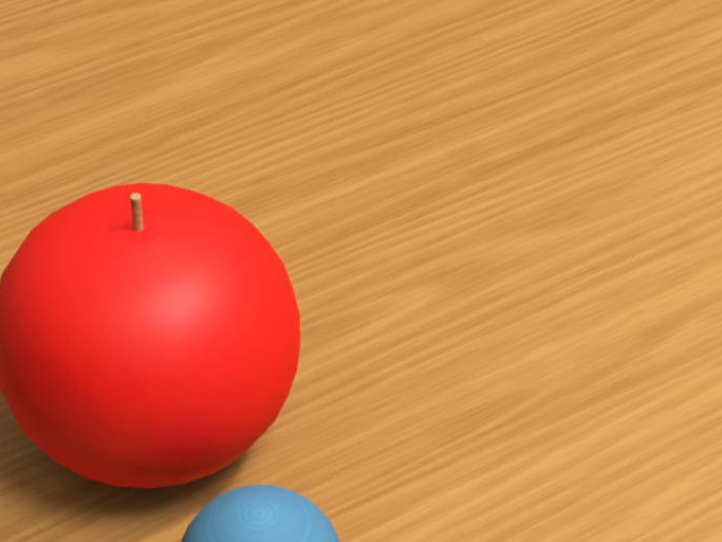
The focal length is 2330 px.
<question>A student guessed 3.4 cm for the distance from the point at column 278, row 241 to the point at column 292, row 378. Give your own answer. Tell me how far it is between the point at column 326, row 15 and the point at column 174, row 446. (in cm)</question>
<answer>22.8</answer>
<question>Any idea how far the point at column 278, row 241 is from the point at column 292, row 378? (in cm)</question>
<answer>9.3</answer>
